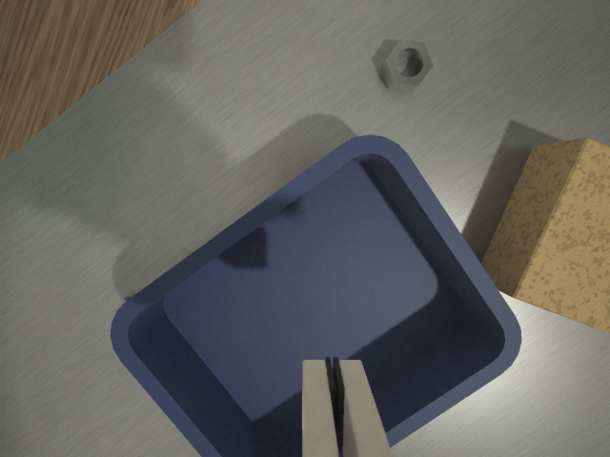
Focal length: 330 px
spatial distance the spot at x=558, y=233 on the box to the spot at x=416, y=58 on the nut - 10 centimeters
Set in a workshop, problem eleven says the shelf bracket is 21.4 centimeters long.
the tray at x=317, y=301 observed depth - 17.2 centimeters
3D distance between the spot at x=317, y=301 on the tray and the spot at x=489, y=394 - 11 centimeters
